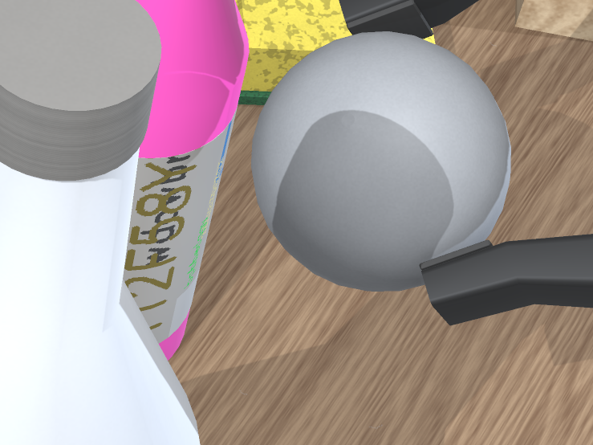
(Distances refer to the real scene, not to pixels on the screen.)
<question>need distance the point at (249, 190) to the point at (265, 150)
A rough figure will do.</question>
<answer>Roughly 0.17 meters.</answer>
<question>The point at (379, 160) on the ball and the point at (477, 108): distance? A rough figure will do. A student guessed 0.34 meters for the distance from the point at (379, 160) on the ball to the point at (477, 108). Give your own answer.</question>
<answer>About 0.03 meters, straight-line.</answer>
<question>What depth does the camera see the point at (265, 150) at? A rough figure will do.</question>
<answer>The depth is 0.58 meters.</answer>
